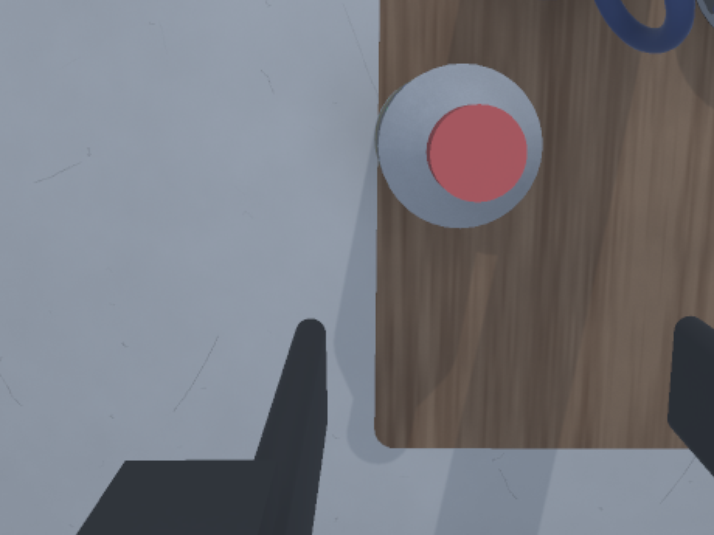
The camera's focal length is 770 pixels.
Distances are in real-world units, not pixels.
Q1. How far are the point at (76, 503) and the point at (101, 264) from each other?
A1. 12.7 cm

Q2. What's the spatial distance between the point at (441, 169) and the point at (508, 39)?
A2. 15 cm

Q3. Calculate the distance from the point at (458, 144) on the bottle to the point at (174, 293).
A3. 19.8 cm

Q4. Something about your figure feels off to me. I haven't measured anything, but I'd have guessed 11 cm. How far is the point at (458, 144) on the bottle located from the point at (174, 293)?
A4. 19.8 cm

